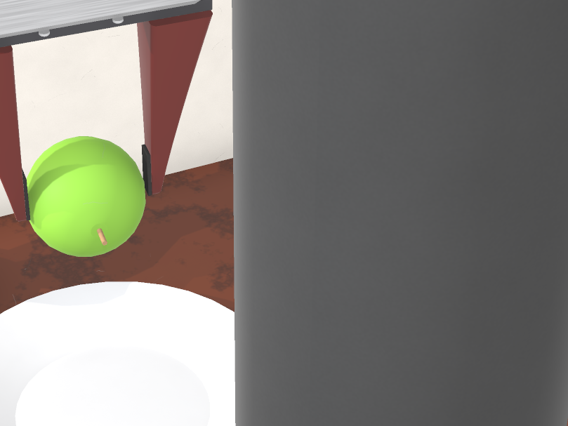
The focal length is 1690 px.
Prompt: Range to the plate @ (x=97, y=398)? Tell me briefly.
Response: About 1.153 meters.

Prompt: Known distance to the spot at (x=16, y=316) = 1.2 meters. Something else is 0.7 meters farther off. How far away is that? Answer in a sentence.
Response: That would be 1.9 meters.

